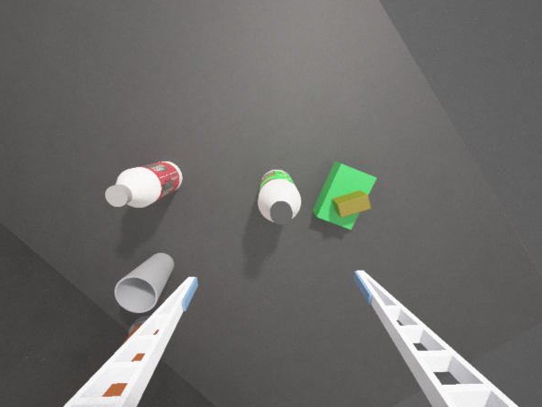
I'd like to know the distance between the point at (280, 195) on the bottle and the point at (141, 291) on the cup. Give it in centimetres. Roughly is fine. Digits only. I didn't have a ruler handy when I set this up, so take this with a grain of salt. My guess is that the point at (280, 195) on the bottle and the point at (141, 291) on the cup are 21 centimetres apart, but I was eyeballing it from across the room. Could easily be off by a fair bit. 37
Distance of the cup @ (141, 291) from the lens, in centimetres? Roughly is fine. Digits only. 50
